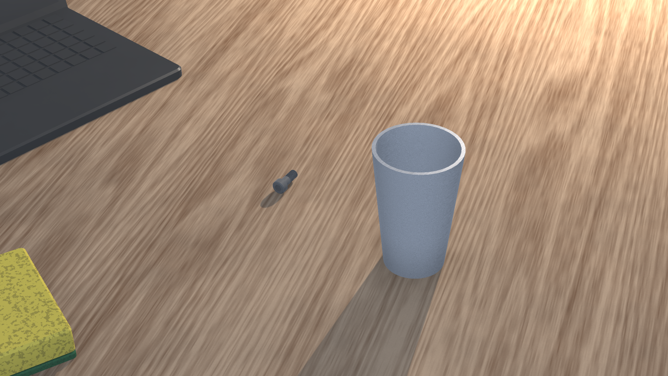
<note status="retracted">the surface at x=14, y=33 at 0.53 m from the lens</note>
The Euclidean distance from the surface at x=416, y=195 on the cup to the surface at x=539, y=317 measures 0.135 m.
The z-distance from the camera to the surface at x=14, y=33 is 1.194 m.
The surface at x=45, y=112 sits 1.062 m from the camera.
